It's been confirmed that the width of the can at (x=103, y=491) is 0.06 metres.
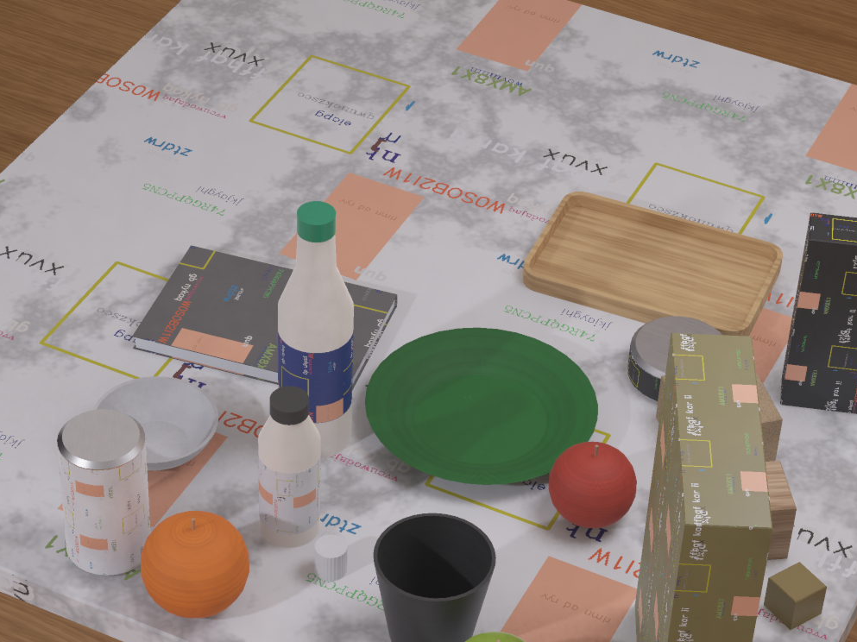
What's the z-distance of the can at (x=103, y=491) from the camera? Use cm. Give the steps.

Physical size = 6.0 cm (your figure)
Opposite edges: (61, 494), (148, 489)
Apparent size = √((148 - 61)² + (494 - 489)²) = 87 px
Focal length ≈ 2500 px
Distance = focal length × physical size / apparent size = 2500 × 6.0 / 87 = 172.4 cm
